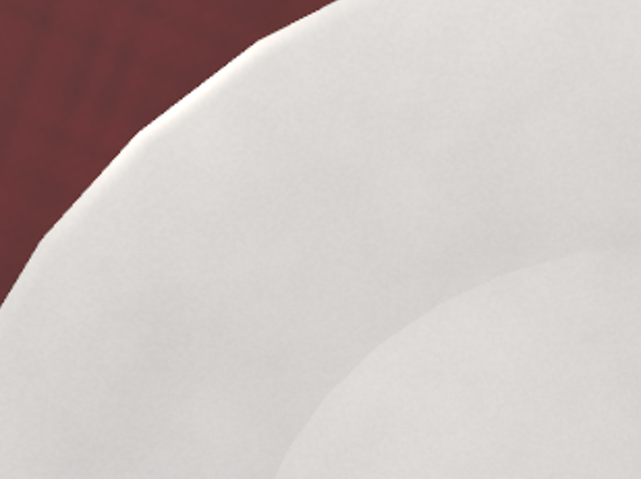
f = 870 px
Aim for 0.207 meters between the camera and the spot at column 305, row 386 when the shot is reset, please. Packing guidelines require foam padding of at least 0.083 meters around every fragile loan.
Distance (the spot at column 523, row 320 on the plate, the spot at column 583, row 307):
0.011 meters
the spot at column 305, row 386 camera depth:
0.16 meters
